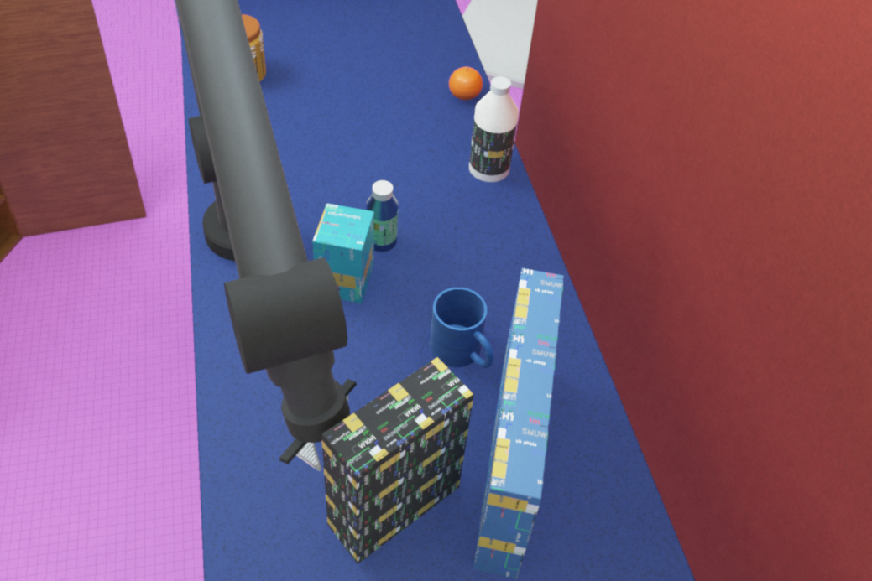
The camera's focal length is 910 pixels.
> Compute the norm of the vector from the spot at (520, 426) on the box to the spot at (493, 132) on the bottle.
0.585 meters
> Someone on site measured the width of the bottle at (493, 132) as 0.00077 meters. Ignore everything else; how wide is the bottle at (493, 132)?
It looks closer to 0.065 meters, so I'd double-check that 0.00077 meters.
